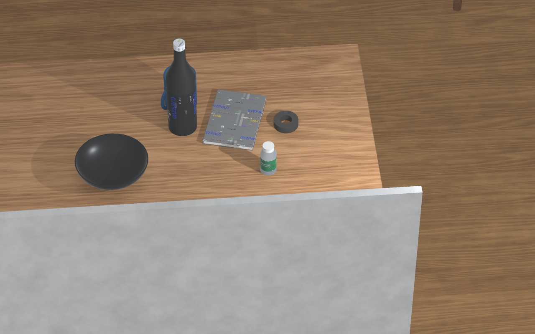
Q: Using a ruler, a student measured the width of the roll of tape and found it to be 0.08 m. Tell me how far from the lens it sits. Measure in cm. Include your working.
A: Physical size ≈ 8.0 cm (your figure)
Edge pixels: (273, 121), (298, 121)
Size in pixels = 298 - 273 = 25 px
Focal length ≈ 1900 px
Depth = focal length · physical size / size in pixels = 1900 · 8.0 / 25 = 608.0 cm
